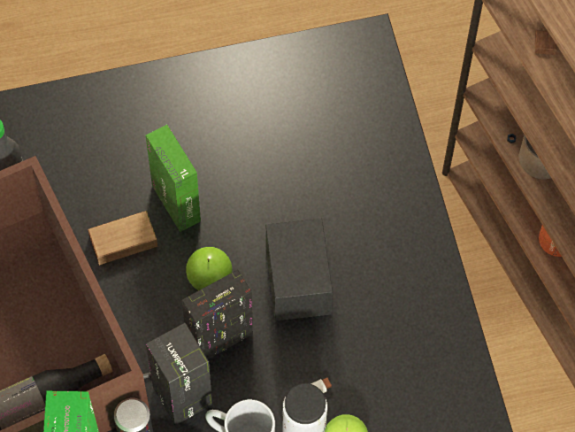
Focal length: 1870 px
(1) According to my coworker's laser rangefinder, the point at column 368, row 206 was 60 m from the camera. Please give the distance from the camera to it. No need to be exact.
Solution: I think there's been a mix-up: it looks like 3 m, not 60 m.
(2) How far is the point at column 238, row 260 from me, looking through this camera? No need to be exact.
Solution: ~3 m
